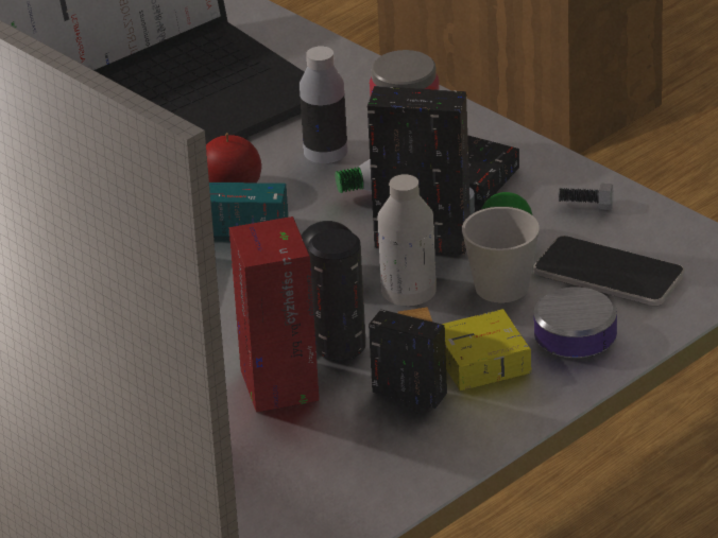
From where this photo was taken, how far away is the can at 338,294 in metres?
3.46m
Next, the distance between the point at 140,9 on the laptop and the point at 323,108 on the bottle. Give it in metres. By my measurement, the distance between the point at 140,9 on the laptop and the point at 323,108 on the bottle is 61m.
I think there's been a mix-up: it looks like 0.32m, not 61m.
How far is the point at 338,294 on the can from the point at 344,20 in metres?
2.13m
